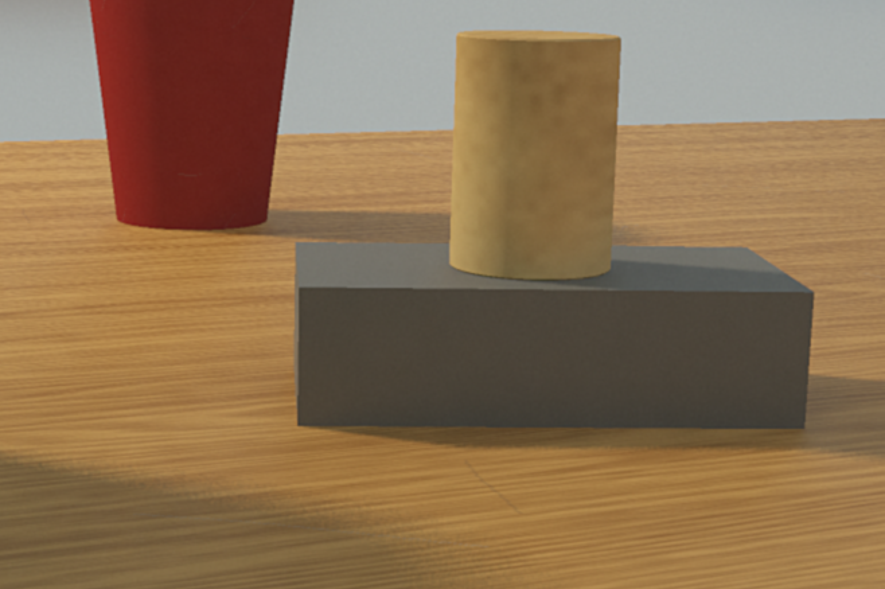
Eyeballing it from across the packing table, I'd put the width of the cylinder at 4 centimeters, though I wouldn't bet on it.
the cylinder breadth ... 3 centimeters
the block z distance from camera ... 33 centimeters
